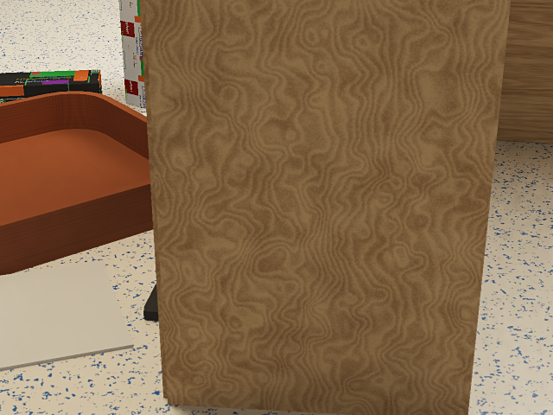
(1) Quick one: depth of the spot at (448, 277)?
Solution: 46.8 cm
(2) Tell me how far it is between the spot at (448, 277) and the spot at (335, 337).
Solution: 6.4 cm
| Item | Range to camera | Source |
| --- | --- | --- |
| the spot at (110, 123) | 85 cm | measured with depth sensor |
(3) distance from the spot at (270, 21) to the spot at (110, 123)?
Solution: 45.1 cm
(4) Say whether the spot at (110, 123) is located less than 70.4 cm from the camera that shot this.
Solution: No
